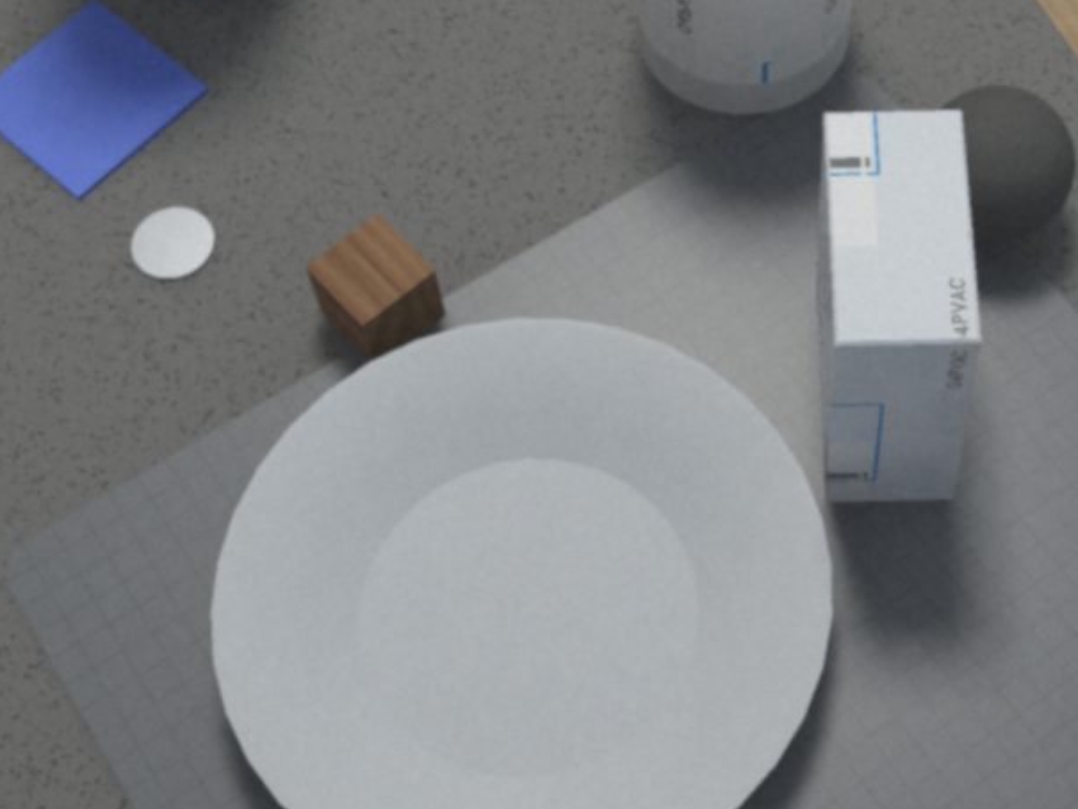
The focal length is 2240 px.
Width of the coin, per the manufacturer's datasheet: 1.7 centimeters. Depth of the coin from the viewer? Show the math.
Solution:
Physical size = 1.7 cm (your figure)
Opposite edges: (135, 263), (210, 225)
Size in pixels = sqrt((210 - 135)**2 + (263 - 225)**2) = 84 px
Distance = focal length * physical size / size in pixels = 2240 * 1.7 / 84 = 45.3 cm
